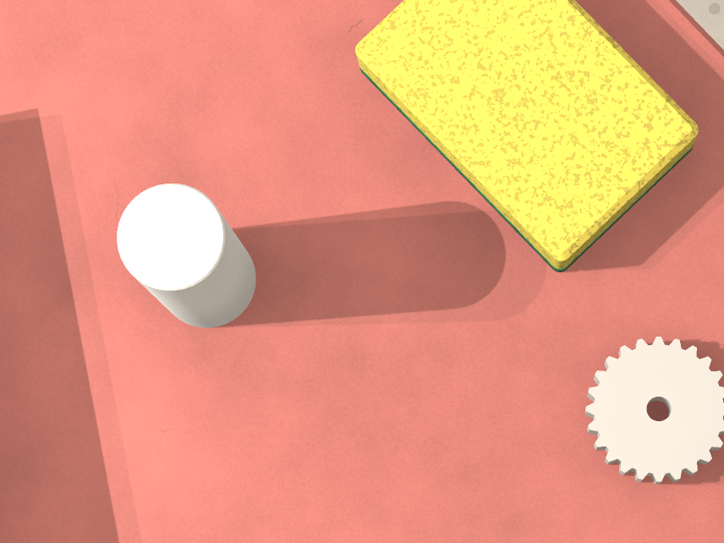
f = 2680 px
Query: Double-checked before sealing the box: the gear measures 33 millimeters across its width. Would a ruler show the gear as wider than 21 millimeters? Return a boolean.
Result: True
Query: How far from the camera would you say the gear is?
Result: About 682 millimeters.
